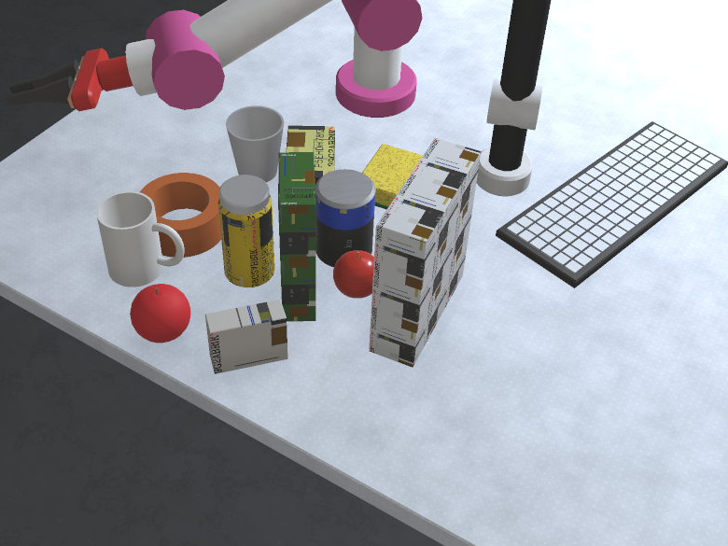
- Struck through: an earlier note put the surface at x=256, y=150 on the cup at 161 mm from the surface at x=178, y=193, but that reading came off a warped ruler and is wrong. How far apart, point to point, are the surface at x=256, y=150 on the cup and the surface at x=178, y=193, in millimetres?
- About 118 mm.
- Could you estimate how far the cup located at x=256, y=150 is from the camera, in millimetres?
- About 1314 mm.
